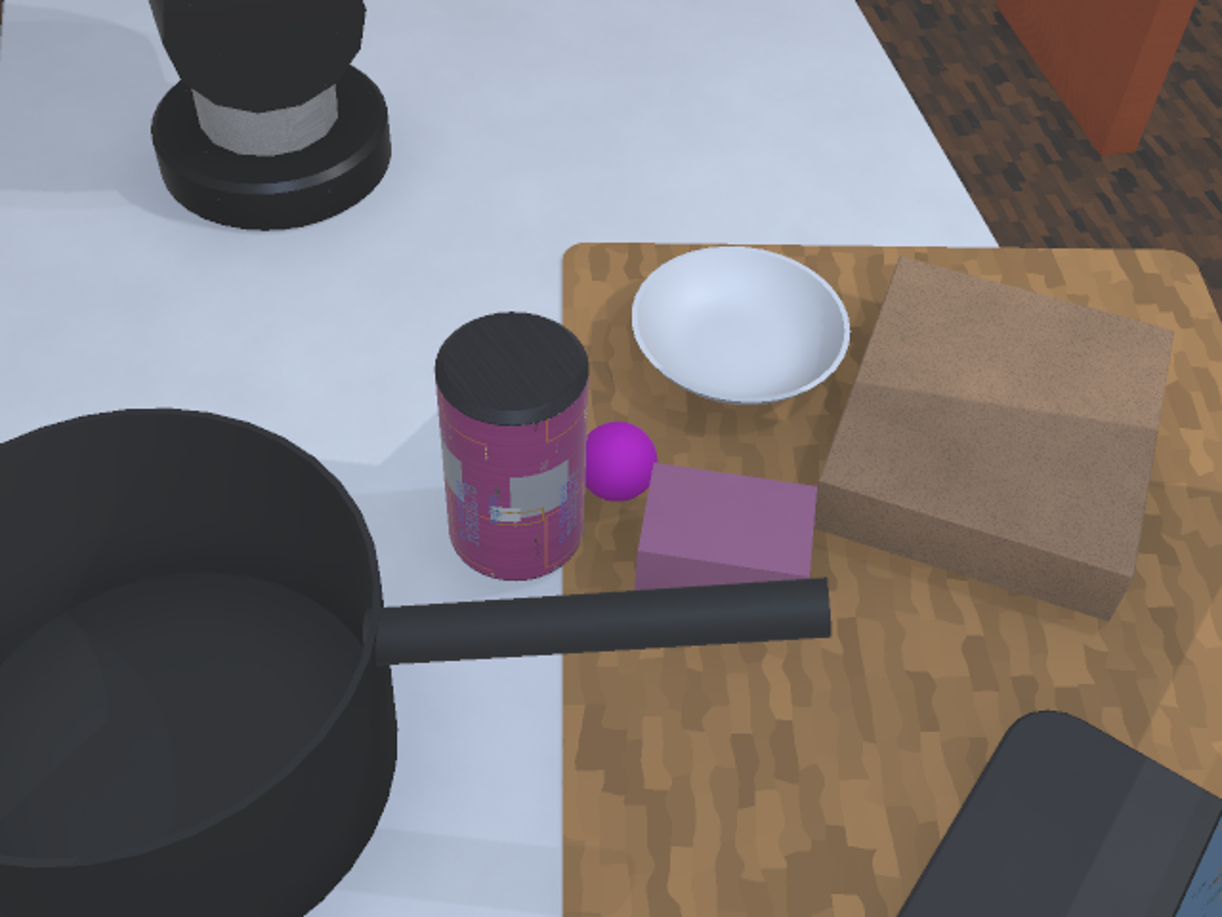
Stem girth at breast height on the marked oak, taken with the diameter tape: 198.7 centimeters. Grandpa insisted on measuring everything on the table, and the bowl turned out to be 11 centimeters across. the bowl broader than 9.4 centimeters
Yep.

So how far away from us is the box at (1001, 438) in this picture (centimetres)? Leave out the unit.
64.9

